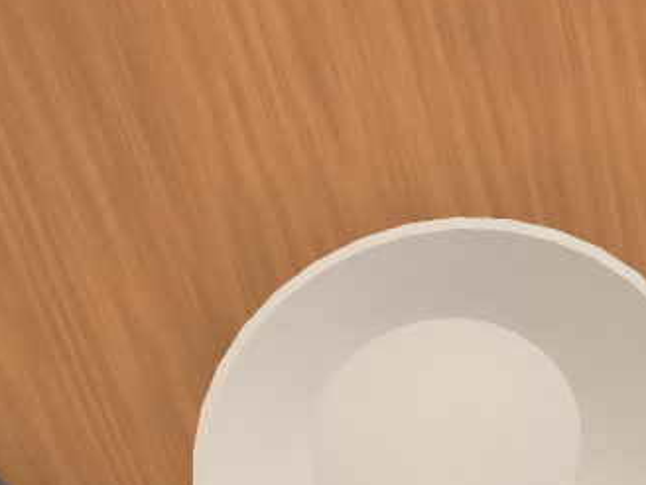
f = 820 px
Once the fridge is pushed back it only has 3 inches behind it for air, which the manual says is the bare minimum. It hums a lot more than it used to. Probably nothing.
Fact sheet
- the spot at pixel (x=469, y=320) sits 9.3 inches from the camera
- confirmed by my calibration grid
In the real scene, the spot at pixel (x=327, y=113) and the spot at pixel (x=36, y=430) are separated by 5.1 inches, point to point.
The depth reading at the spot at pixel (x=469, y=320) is 9.3 inches.
